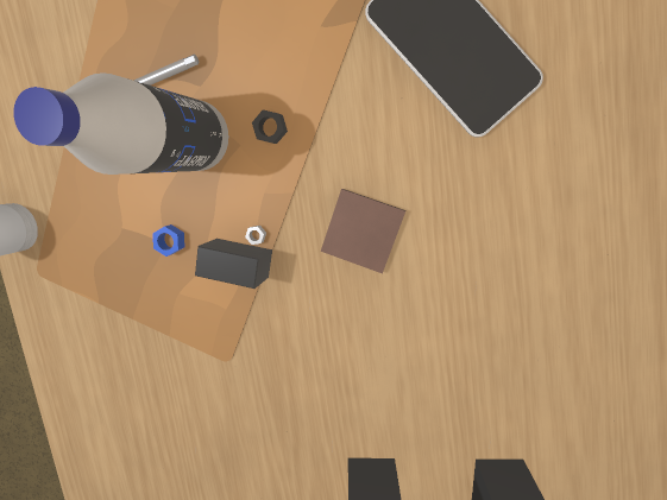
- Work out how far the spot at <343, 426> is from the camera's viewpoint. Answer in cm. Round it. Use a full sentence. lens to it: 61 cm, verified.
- The spot at <343, 426> has a depth from the camera of 61 cm.
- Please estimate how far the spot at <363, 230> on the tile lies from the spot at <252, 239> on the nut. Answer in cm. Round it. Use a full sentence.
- As the crow flies, the spot at <363, 230> on the tile to the spot at <252, 239> on the nut is 14 cm.
